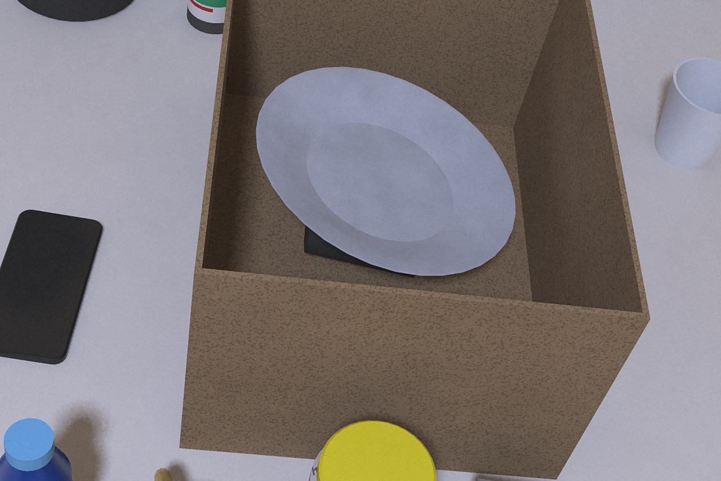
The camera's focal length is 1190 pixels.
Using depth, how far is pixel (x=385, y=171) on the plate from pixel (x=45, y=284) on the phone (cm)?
29.8 cm

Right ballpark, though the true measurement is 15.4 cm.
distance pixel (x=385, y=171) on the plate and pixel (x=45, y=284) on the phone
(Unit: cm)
15.4 cm

